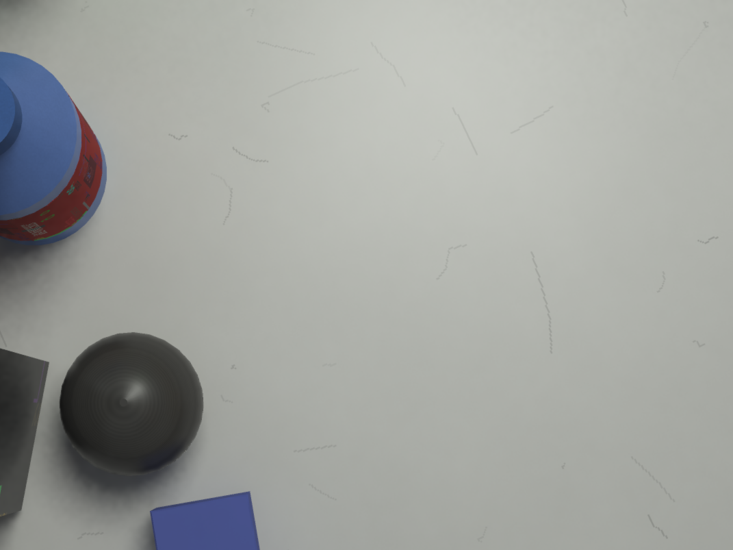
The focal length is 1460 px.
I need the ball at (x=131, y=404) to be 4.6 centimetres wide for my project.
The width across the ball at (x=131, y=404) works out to 5.5 centimetres.
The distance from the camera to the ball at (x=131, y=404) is 55 centimetres.
